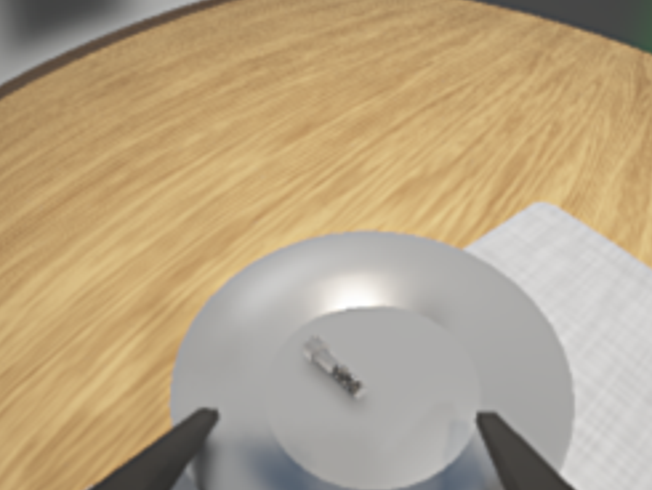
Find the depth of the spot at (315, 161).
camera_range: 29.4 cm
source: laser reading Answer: 29.4 cm
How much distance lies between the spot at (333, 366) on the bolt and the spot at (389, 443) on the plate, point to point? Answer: 3.4 cm
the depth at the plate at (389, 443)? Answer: 14.6 cm
